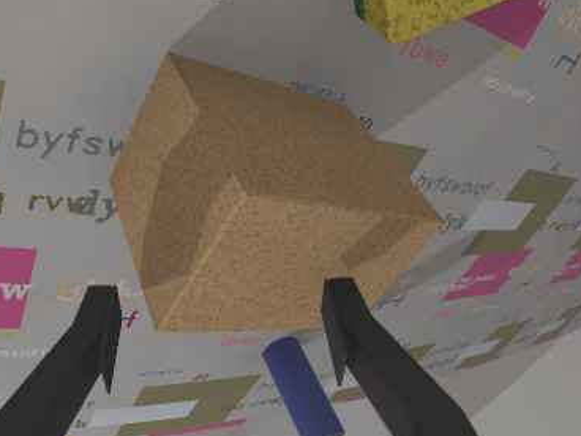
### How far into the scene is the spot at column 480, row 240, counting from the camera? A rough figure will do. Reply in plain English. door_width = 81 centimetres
Roughly 38 centimetres from the viewpoint.

